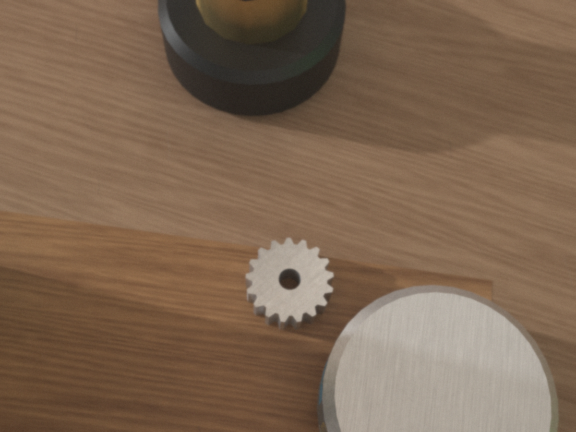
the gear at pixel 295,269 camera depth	31.9 centimeters
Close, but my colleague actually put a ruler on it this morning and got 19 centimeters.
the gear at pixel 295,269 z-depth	19 centimeters
